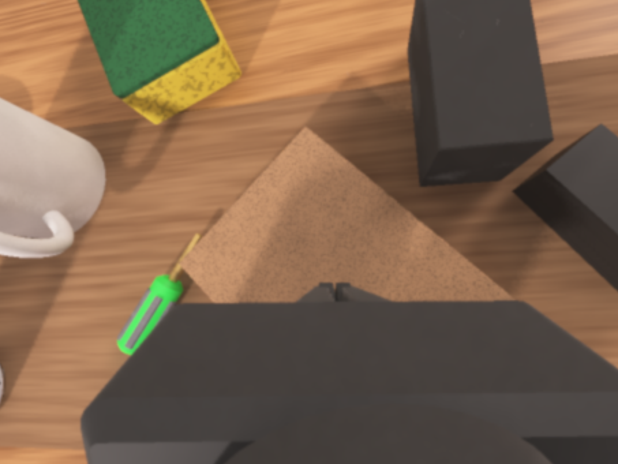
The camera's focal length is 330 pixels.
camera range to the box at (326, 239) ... 0.175 m
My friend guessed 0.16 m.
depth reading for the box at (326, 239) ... 0.175 m
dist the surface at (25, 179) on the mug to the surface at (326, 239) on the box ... 0.172 m
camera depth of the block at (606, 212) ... 0.145 m
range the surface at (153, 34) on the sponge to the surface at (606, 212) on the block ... 0.259 m
